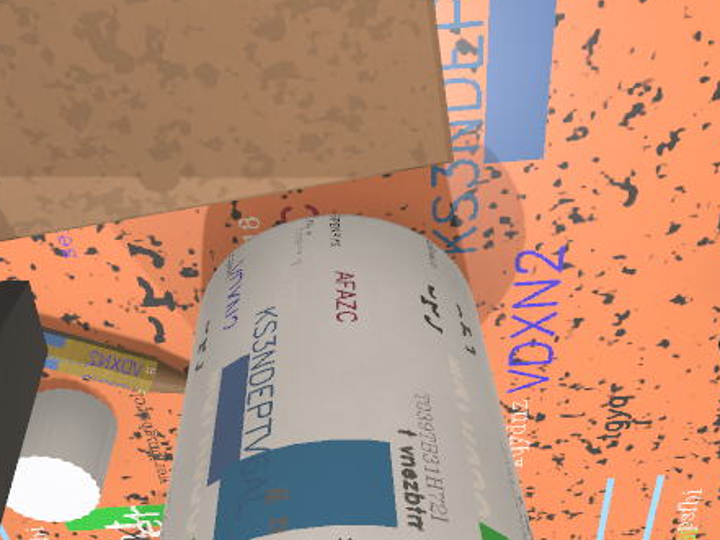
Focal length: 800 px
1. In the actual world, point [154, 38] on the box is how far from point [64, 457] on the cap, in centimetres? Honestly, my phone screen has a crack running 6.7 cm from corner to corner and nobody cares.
about 16.4 centimetres
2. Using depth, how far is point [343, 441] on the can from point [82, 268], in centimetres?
about 10.1 centimetres
